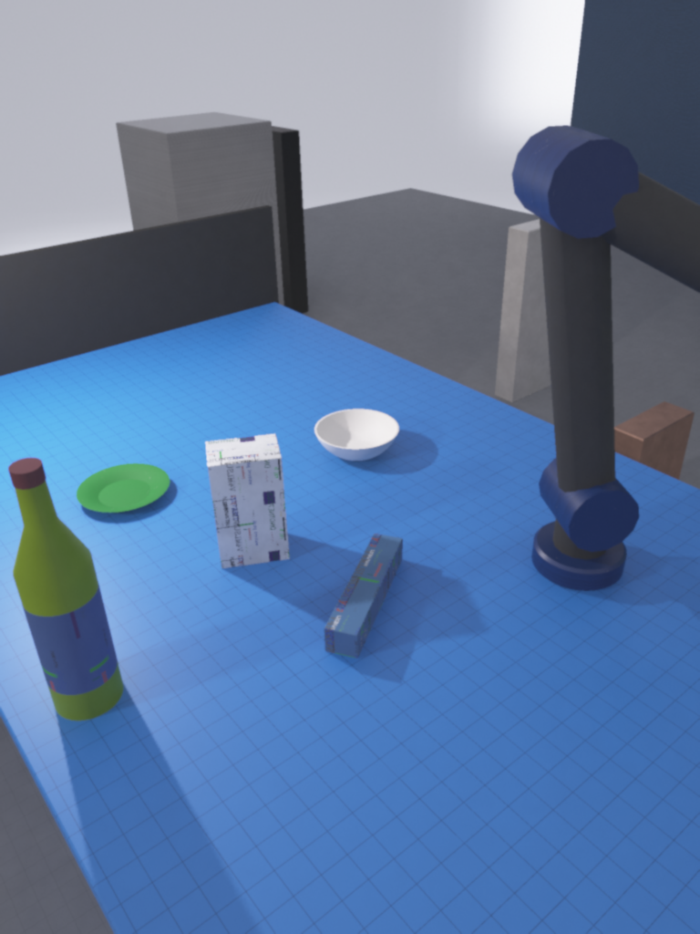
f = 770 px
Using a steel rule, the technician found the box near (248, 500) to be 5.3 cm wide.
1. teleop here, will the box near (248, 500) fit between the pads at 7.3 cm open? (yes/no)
Yes.
